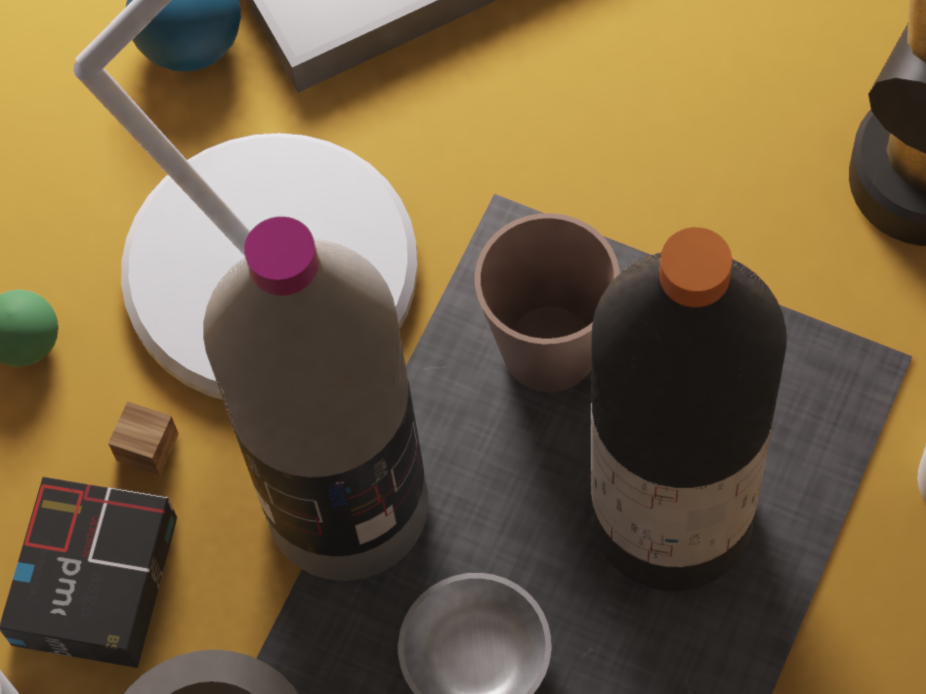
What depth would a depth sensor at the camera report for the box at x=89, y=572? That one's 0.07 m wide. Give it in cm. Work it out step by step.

True size = 7.0 cm (as stated)
Edges: (21, 553), (157, 589)
Apparent size = √((157 - 21)² + (589 - 553)²) = 141 px
Focal length ≈ 2360 px
Distance = focal length × true size / apparent size = 2360 × 7.0 / 141 = 117.2 cm
